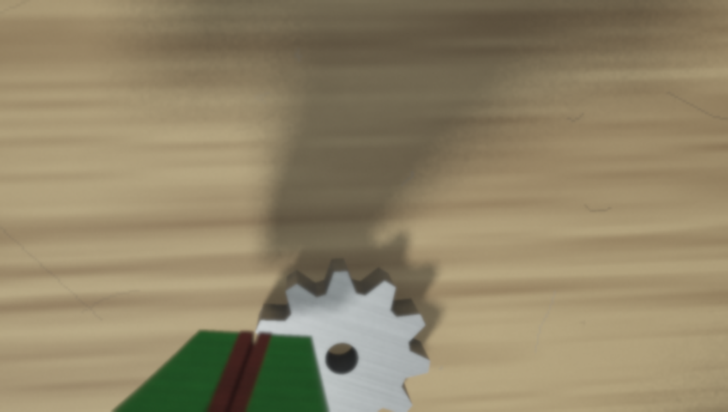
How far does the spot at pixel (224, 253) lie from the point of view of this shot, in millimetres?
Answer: About 127 millimeters.
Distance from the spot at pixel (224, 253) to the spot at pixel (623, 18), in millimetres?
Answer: approx 91 millimeters
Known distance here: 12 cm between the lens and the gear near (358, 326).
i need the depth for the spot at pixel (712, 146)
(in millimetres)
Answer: 131 millimeters.
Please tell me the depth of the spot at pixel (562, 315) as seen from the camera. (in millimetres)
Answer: 134 millimeters from the camera.
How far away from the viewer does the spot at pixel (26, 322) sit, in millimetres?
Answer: It's 124 millimeters away.
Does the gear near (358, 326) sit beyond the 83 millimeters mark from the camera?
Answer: yes
